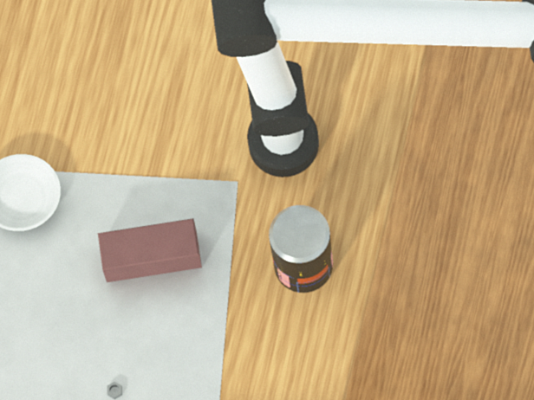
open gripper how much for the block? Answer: 0.06 meters
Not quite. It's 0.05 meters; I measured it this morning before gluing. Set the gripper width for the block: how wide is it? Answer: 0.05 meters
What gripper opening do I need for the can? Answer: 0.06 meters
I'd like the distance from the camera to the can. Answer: 3.23 meters
